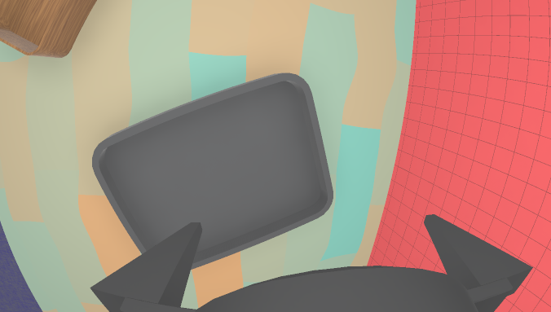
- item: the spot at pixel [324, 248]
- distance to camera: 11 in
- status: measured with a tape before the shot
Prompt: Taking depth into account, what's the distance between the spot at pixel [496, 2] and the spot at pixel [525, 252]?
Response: It comes to 17.5 in.

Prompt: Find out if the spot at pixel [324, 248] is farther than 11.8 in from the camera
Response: No.

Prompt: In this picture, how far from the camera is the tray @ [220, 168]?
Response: 8.4 in.

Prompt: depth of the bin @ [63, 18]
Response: It's 4.6 in away.

